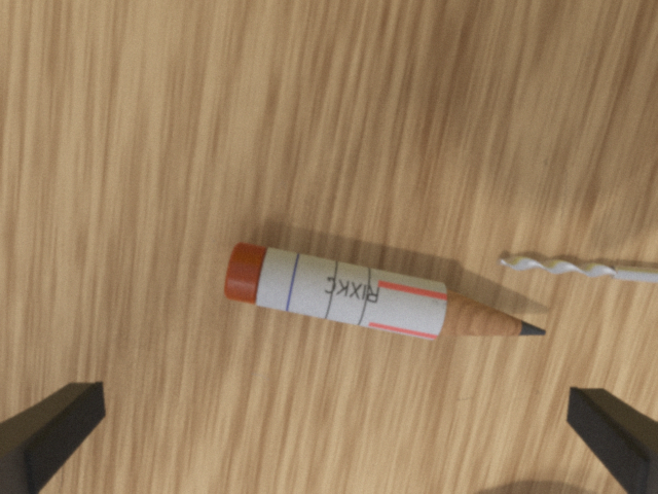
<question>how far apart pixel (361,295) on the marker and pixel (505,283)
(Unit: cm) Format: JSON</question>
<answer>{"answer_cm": 5.3}</answer>
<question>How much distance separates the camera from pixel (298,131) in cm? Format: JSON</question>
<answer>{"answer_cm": 15.5}</answer>
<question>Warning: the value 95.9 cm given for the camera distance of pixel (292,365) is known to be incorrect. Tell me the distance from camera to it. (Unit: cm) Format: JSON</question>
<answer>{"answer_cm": 17.1}</answer>
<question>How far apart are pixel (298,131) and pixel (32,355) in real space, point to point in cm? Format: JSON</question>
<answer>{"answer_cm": 12}</answer>
